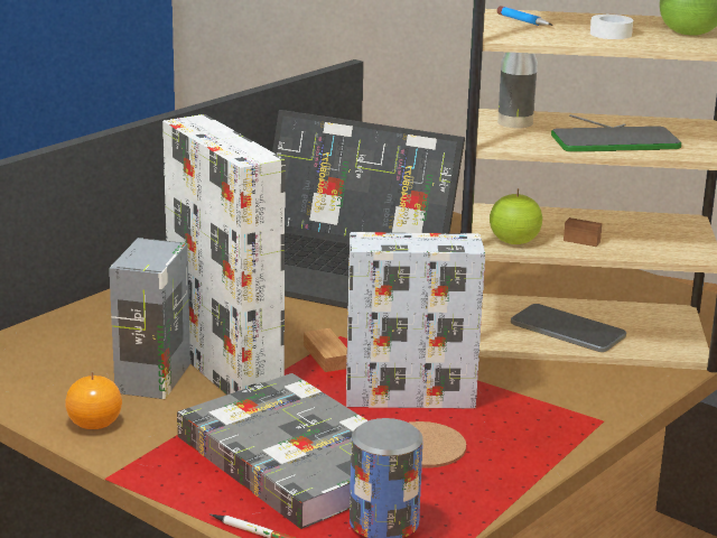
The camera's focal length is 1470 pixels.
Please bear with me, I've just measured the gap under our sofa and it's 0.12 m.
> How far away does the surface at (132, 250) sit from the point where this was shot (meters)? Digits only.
1.8
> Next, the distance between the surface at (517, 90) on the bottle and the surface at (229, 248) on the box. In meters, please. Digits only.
0.44
